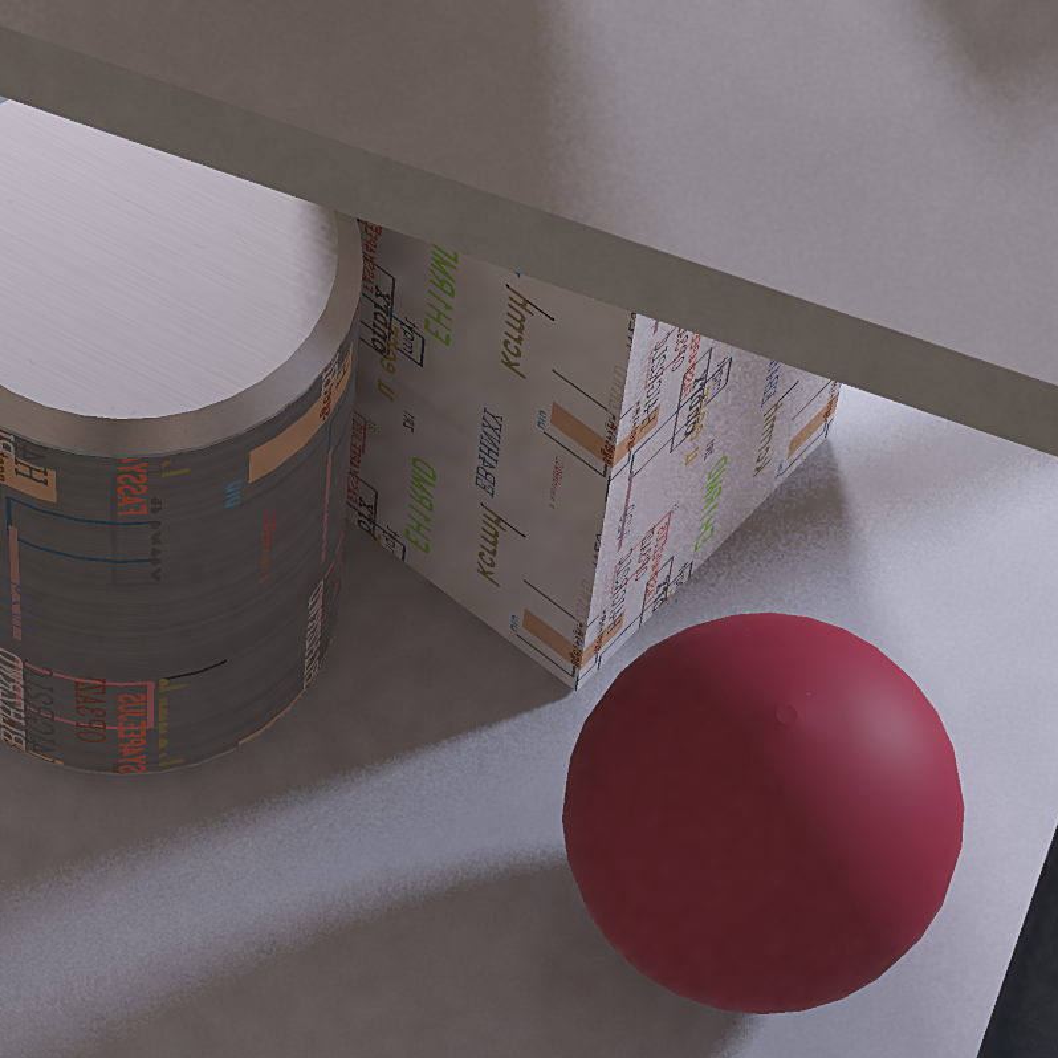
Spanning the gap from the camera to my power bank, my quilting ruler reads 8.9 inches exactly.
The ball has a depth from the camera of 30 inches.
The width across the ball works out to 2.6 inches.
